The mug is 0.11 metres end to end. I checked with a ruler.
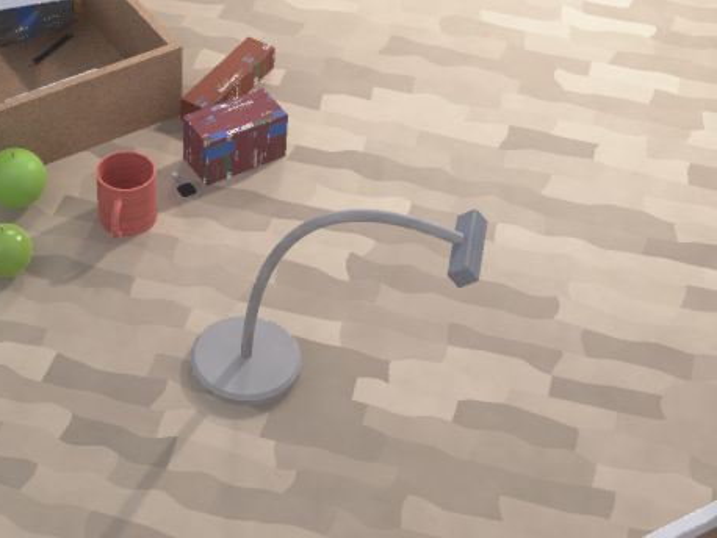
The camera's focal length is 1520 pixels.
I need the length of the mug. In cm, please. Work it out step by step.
Actual size ≈ 11.0 cm (from the question)
So the length is 11.0 cm.
